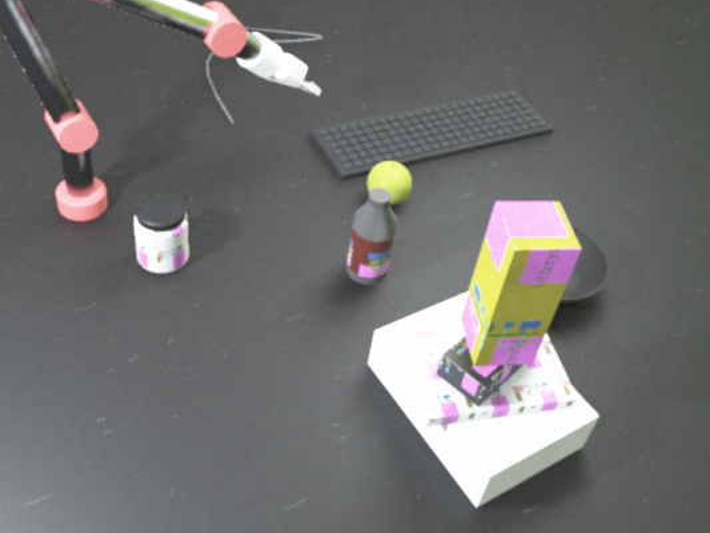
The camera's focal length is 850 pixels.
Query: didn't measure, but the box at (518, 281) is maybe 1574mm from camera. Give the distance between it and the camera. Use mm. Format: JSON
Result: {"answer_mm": 891}
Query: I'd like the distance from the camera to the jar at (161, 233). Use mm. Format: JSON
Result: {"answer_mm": 1152}
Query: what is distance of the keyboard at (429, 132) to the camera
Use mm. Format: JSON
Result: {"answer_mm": 1489}
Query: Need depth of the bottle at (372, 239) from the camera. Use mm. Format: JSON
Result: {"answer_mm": 1173}
